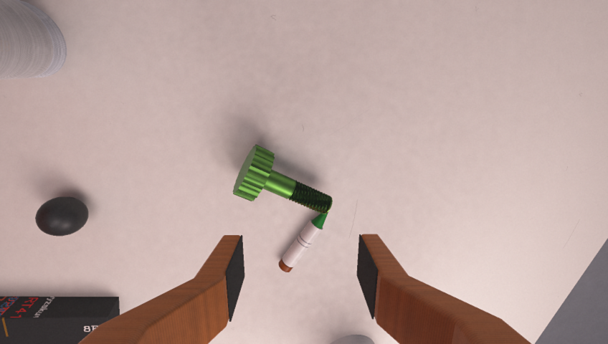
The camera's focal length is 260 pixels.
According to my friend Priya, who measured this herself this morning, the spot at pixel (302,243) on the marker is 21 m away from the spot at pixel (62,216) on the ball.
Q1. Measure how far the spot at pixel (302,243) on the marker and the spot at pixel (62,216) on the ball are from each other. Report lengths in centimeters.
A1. Roughly 21 centimeters. The 21 m figure must have the wrong number or unit.

